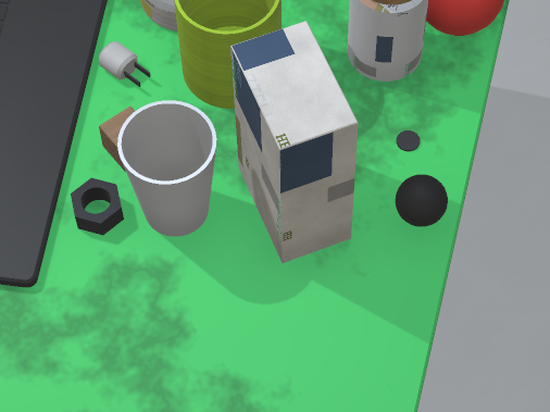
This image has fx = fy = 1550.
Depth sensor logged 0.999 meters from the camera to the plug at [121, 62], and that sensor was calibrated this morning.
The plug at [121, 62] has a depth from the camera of 0.999 meters.
